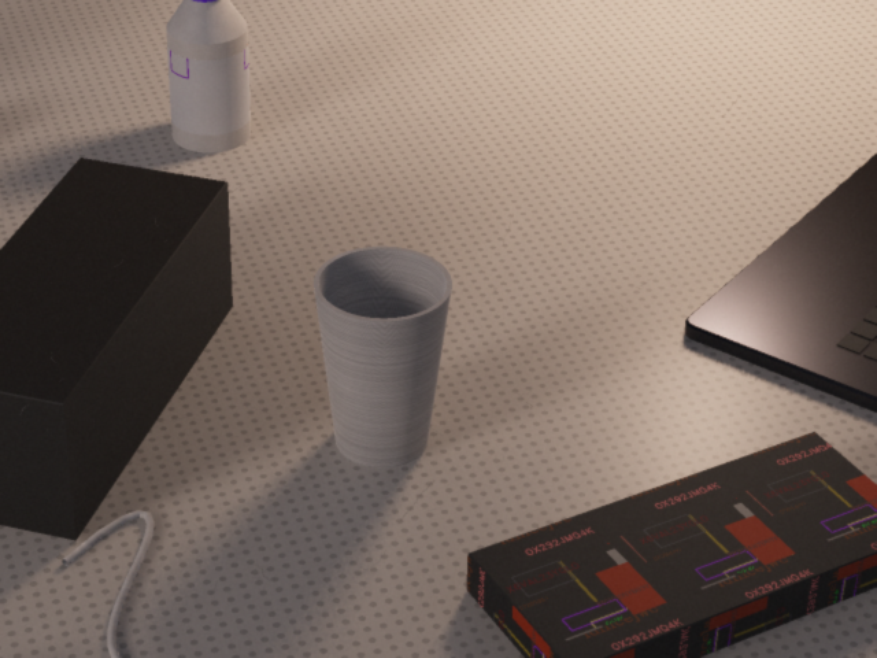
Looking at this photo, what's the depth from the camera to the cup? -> 4 feet
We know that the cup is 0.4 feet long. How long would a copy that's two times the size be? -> 0.8 feet
